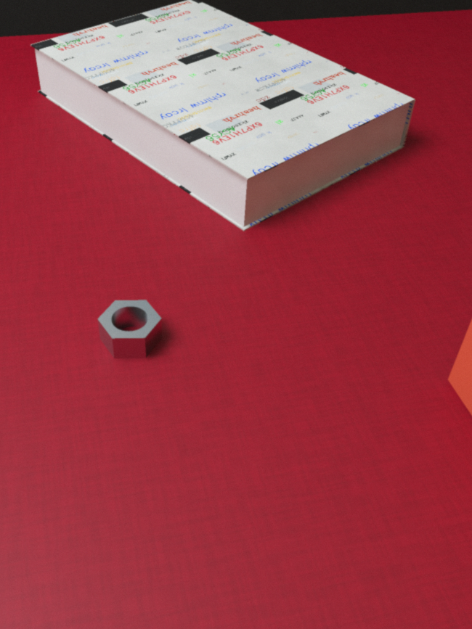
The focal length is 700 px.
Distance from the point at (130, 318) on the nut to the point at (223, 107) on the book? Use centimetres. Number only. 17
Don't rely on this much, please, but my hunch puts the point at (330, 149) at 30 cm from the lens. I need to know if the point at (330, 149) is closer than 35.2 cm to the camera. no
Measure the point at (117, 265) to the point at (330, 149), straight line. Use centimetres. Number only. 14.9
